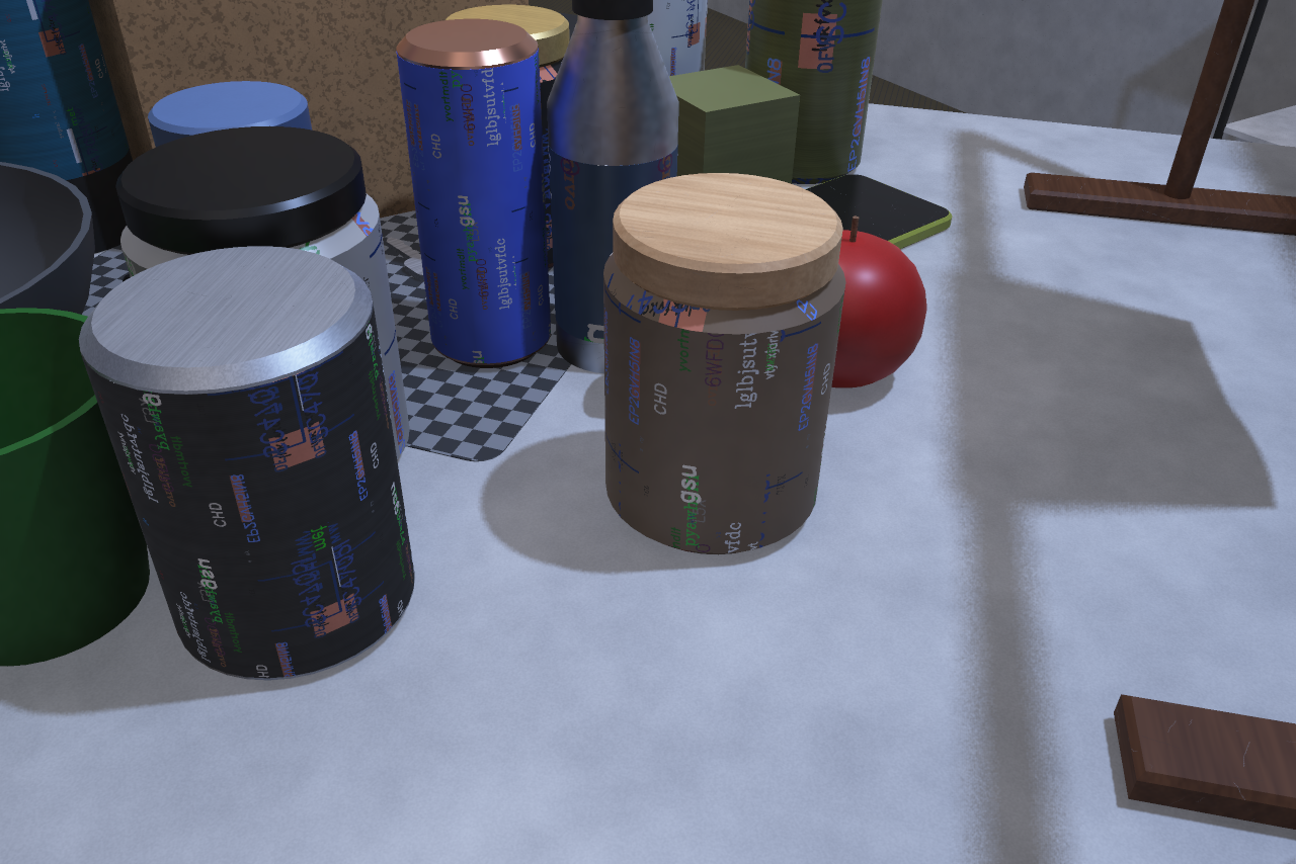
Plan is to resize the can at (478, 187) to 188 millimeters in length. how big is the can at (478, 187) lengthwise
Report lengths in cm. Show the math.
Distance from the camera ≈ 43.1 cm
Edges: (465, 19), (486, 367)
Span in pixels = √((486 - 465)² + (367 - 19)²) = 349 px
Focal length ≈ 1070 px
True span = distance from the camera × span in pixels / focal length = 43.1 × 349 / 1070 = 14.1 cm
